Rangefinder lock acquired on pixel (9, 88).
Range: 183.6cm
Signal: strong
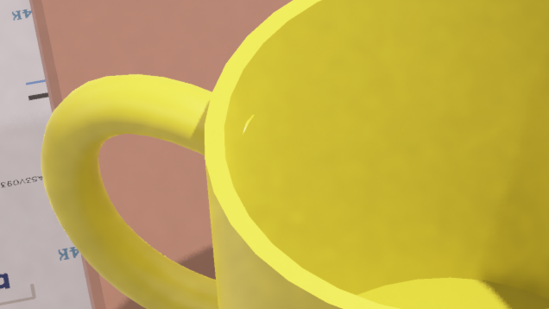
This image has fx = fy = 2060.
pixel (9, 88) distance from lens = 183.6cm
